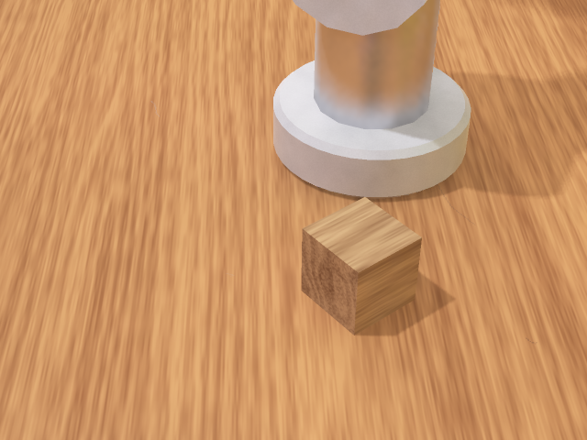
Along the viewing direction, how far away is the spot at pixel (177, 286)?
Its depth is about 20.9 inches.
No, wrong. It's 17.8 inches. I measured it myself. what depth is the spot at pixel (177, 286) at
That's 17.8 inches.
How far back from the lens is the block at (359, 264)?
The camera is 16.1 inches from the block at (359, 264).
